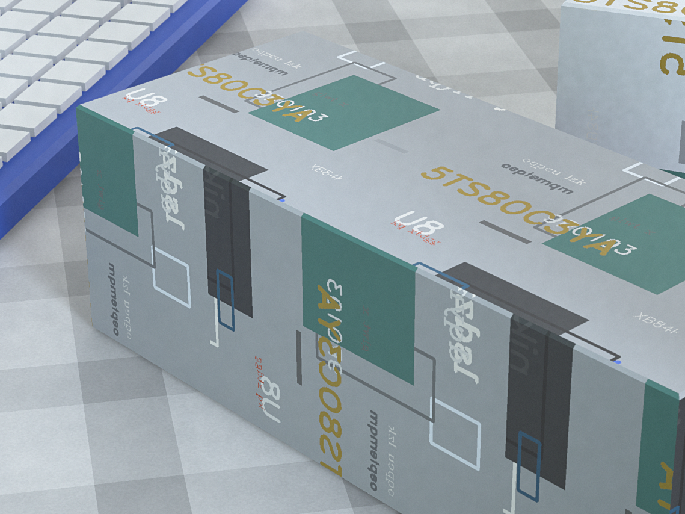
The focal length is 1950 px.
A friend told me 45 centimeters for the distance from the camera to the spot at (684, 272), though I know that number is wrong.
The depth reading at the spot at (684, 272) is 41 centimeters.
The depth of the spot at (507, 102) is 66 centimeters.
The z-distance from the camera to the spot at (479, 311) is 40 centimeters.
